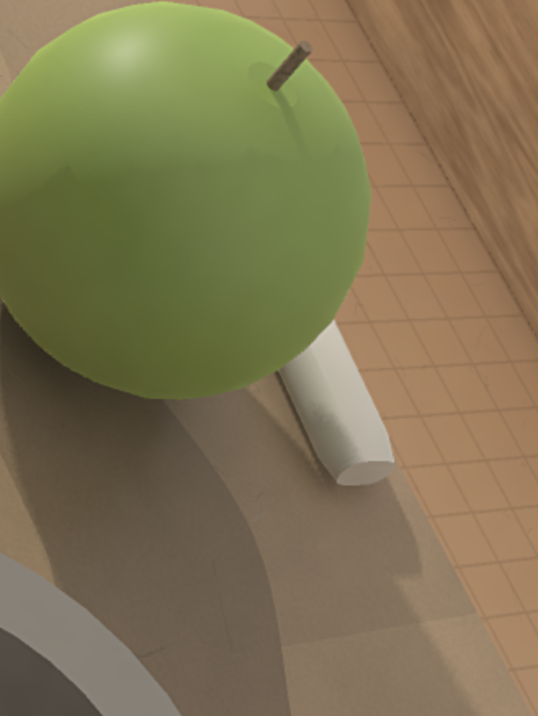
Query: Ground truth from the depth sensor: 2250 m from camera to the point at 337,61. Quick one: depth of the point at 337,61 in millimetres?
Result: About 2250 millimetres, going by the photo. Is 2250 m a typo?
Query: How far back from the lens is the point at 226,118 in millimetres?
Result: About 533 millimetres.
